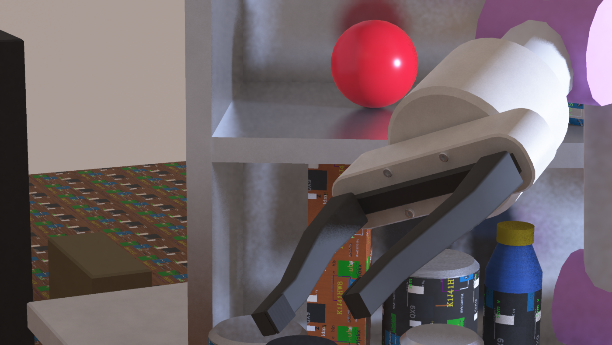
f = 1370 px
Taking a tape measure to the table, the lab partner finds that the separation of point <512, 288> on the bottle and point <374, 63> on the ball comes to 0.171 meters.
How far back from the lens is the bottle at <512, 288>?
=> 0.836 meters
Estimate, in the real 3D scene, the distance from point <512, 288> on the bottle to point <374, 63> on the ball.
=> 0.171 meters
